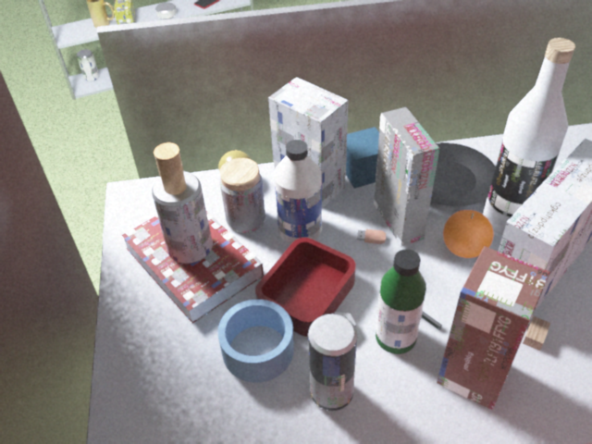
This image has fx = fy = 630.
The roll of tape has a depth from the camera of 84 centimeters.
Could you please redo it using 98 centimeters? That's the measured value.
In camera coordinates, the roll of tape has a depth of 98 centimeters.
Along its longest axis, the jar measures 13 centimeters.
